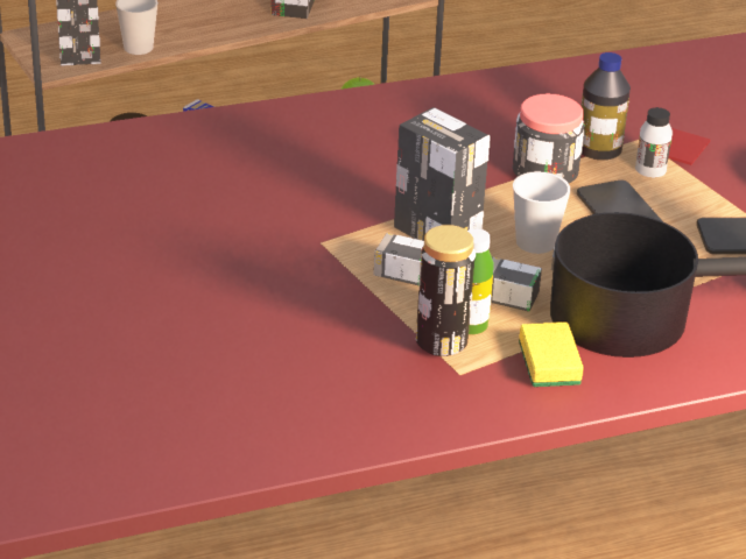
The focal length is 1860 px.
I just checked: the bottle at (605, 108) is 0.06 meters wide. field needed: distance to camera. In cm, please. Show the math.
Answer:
Actual size = 6.0 cm (given)
Opposite edges: (582, 103), (627, 109)
Apparent size = sqrt((627 - 582)**2 + (109 - 103)**2) = 45 px
Distance from the camera = focal length * actual size / apparent size = 1860 * 6.0 / 45 = 248.0 cm
